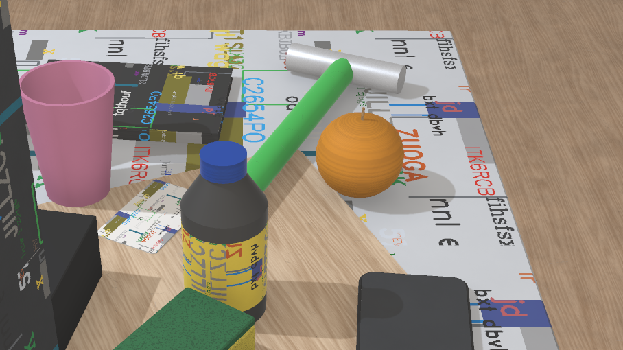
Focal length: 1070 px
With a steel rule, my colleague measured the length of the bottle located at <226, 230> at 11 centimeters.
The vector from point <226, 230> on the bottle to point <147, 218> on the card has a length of 17 centimeters.
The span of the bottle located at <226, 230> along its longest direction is 11 centimeters.
